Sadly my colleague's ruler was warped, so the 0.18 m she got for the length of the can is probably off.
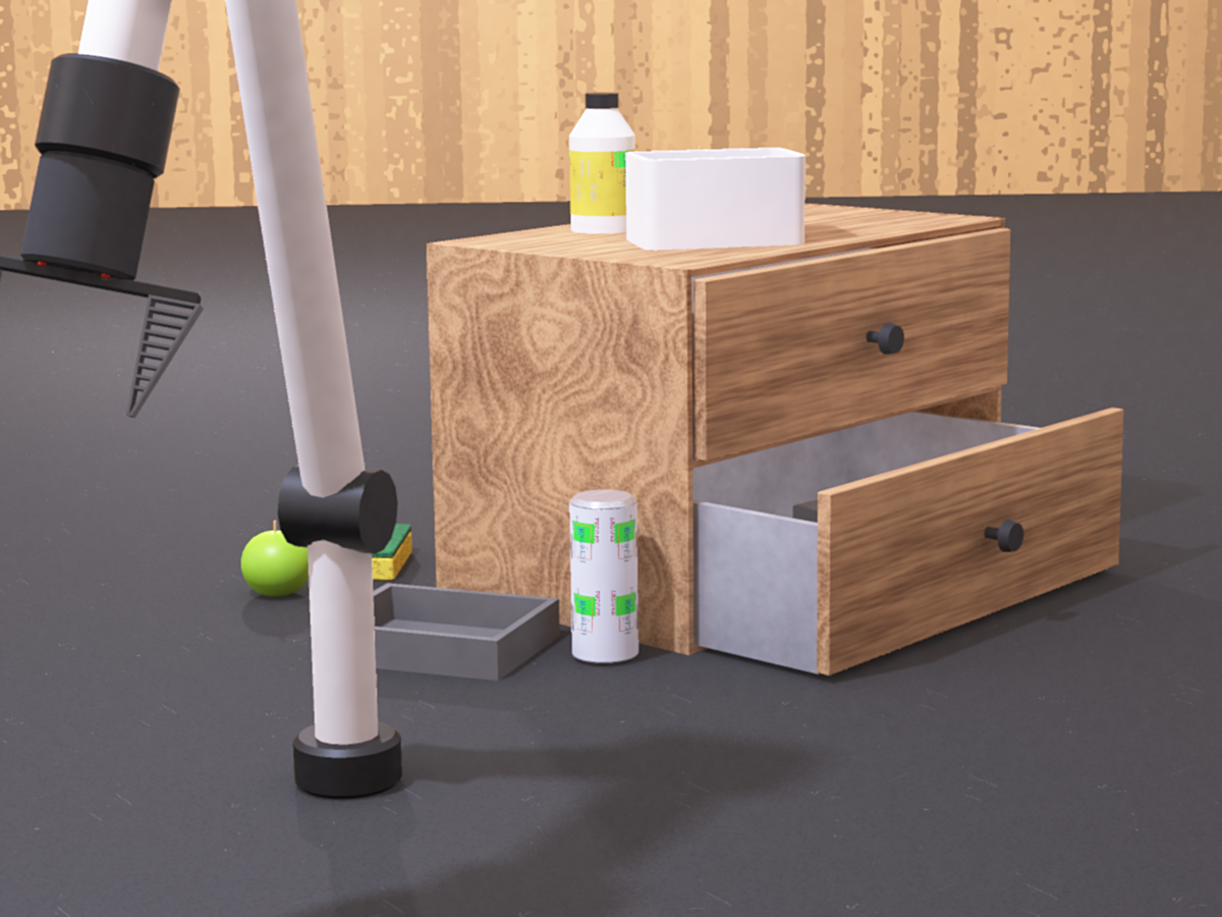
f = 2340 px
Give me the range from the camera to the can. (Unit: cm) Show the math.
Actual size ≈ 13.9 cm
Edge pixels: (603, 490), (605, 665)
Size in the image = √((605 - 603)² + (665 - 490)²) = 175 px
Depth = focal length · actual size / size in the image = 2340 · 13.9 / 175 = 185.9 cm
